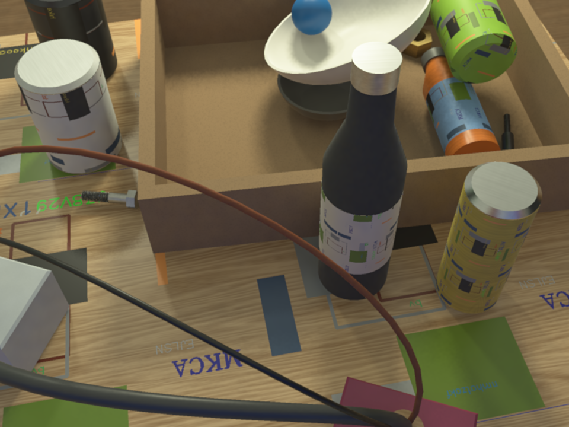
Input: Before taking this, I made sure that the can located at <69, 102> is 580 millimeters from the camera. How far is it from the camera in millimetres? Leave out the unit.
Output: 580
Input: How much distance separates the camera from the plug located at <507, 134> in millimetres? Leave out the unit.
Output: 657
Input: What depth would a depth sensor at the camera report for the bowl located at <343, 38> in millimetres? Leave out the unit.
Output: 708
